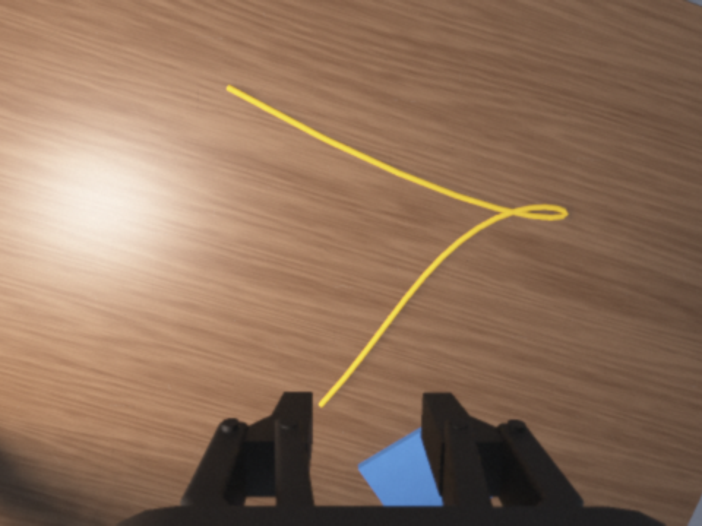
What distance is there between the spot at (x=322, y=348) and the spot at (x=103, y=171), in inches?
Straight line: 8.7 inches.
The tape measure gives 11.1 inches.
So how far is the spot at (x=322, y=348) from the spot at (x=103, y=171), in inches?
It's 11.1 inches.
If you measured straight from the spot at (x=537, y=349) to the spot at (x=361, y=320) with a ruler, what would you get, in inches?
It comes to 7.5 inches.
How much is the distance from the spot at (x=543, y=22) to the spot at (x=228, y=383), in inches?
It comes to 18.8 inches.
